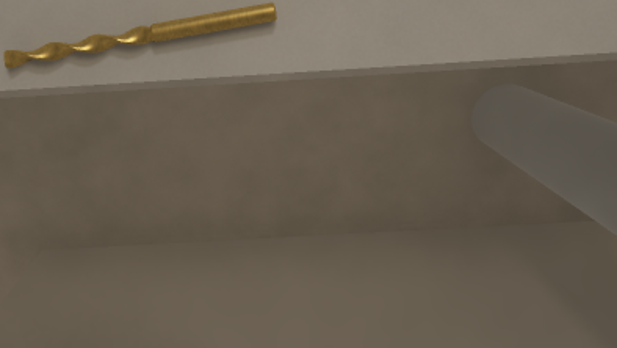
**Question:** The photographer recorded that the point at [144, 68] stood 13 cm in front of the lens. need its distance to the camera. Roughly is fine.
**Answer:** The camera is 13 cm from the point at [144, 68].

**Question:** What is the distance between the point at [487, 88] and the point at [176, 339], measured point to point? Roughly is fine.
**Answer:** Straight line: 54 cm.

